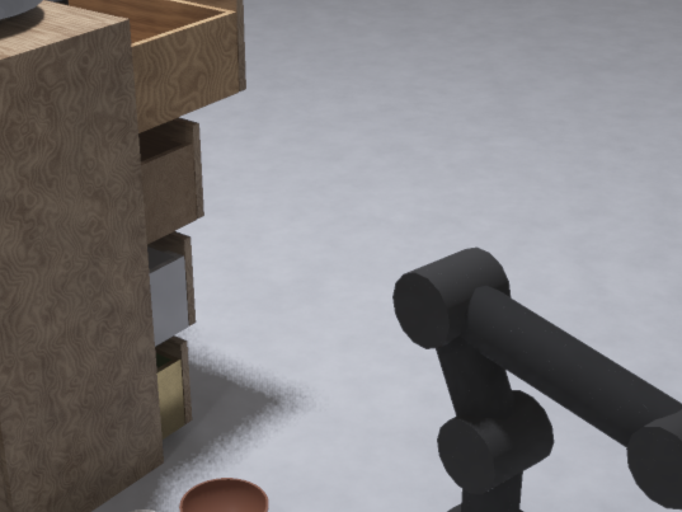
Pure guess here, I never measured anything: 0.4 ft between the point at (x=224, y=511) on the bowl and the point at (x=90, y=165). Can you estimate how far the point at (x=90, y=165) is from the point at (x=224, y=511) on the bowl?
1.5 ft

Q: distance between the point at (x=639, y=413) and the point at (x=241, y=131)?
5.2 ft

